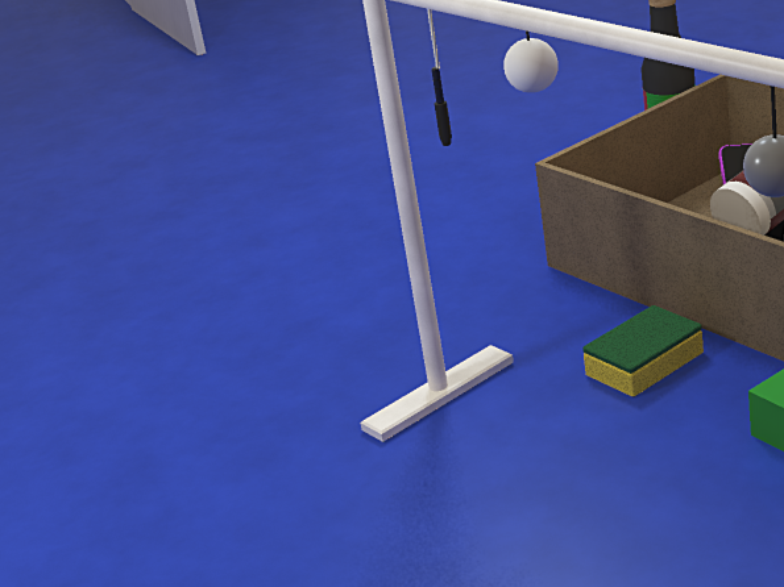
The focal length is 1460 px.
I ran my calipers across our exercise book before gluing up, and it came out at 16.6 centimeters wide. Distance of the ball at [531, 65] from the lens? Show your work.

Actual size ~ 3.8 cm
Opposite edges: (506, 77), (554, 53)
Apparent size = sqrt((554 - 506)**2 + (77 - 53)**2) = 54 px
Distance from the camera = focal length * actual size / apparent size = 1460 * 3.8 / 54 = 102.7 cm
